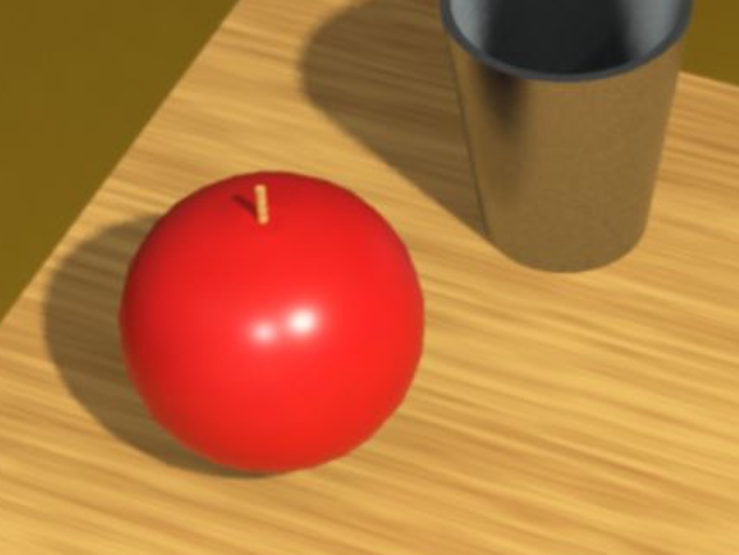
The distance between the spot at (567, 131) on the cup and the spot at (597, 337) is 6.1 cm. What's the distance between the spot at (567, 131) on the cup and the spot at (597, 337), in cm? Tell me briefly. It comes to 6.1 cm.
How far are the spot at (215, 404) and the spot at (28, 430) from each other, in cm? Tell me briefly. It comes to 7.6 cm.
